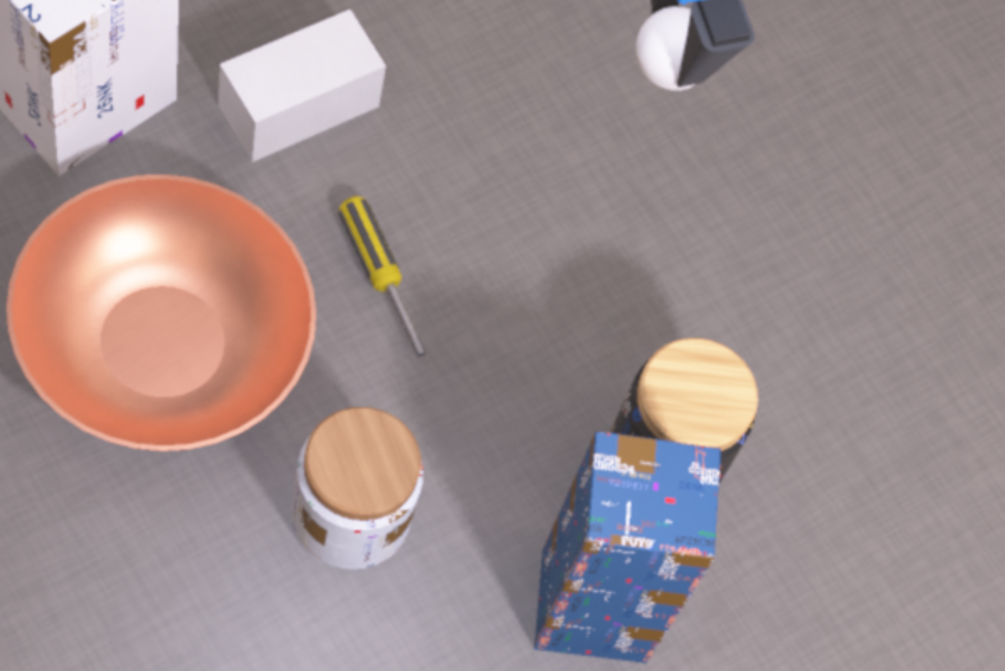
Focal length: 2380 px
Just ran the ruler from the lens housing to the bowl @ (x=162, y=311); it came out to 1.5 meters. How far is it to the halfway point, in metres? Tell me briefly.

Going by the figure you gave, it's 0.75 meters.

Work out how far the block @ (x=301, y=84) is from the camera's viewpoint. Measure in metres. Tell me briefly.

The depth is 1.52 meters.

